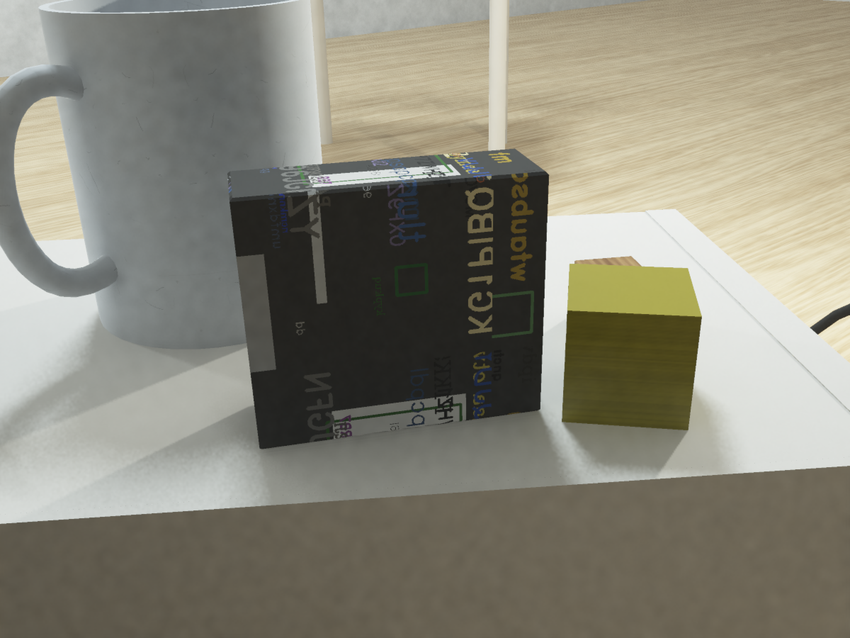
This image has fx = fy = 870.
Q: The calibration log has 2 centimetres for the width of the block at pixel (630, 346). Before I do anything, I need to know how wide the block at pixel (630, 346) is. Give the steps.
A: True size ≈ 2.0 cm (from the question)
No estimate is needed, so the answer is 2.0 cm.
